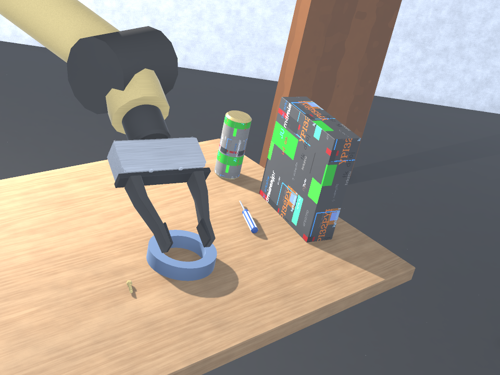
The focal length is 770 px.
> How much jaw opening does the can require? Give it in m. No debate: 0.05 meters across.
0.05 meters
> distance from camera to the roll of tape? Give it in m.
1.16 meters
